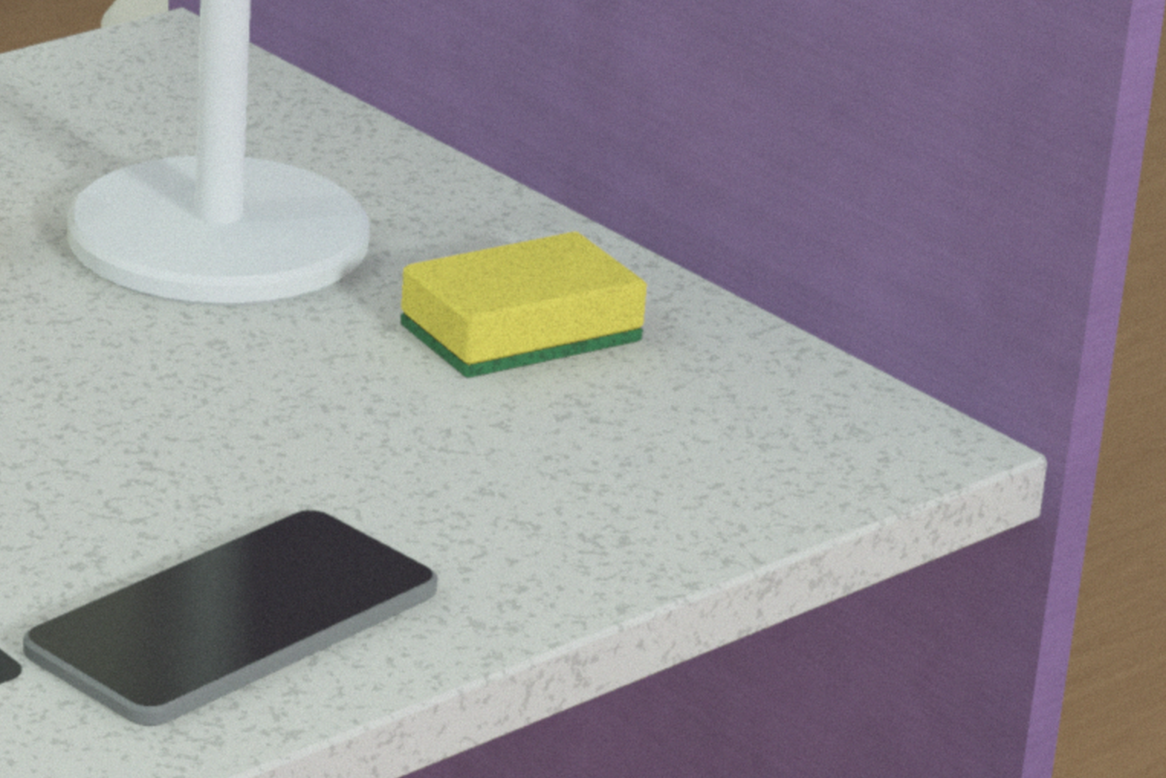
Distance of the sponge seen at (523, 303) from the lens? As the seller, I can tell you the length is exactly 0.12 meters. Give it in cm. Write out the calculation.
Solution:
Actual size = 12.0 cm (as stated)
Edges: (406, 327), (643, 280)
Size in pixels = sqrt((643 - 406)^2 + (327 - 280)^2) = 242 px
Focal length: about 4000 px
Distance = focal length * actual size / size in pixels = 4000 * 12.0 / 242 = 198.3 cm
